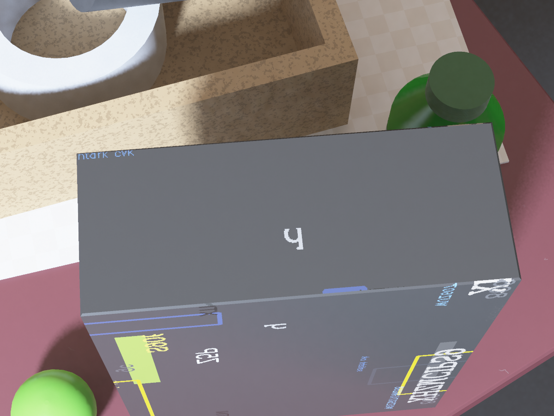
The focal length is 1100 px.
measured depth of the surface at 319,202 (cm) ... 40.3
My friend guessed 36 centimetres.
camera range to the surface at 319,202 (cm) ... 40.3
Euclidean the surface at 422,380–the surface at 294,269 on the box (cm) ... 15.7
